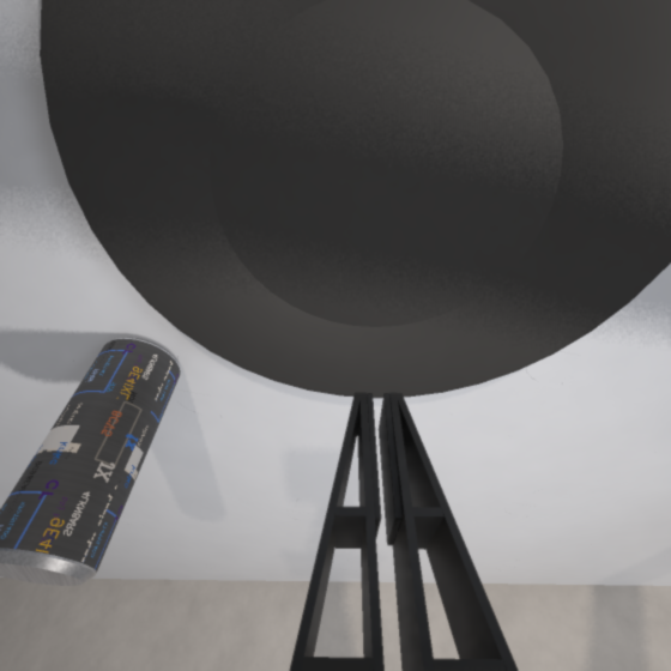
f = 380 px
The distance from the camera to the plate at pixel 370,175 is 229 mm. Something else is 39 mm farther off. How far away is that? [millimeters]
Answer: 268
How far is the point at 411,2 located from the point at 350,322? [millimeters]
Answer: 204
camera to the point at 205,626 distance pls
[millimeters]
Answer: 1070
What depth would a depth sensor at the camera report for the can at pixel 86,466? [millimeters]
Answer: 273
